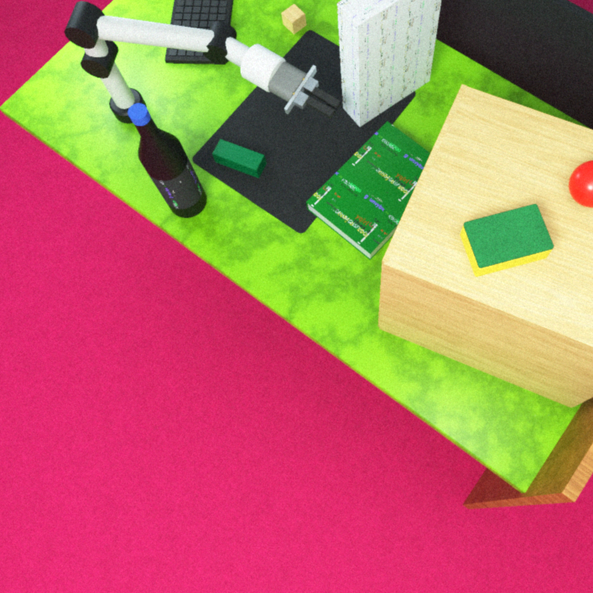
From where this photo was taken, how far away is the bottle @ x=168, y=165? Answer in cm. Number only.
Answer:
110.1
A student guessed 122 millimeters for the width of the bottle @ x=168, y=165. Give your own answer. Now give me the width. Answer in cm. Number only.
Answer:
7.2
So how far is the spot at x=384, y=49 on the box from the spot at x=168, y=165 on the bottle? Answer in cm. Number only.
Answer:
43.8
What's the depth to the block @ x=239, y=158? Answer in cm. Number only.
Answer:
127.8
